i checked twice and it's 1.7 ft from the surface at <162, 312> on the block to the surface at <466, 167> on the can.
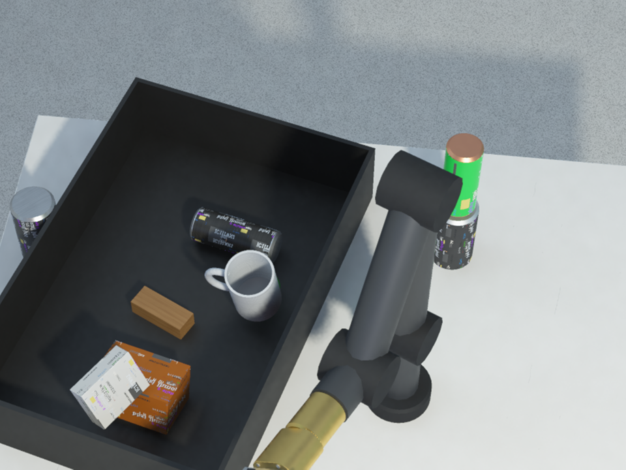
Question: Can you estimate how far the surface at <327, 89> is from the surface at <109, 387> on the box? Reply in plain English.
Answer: Straight line: 5.7 ft.

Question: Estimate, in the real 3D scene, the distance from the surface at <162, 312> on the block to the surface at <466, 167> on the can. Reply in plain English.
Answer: I get 1.7 ft.

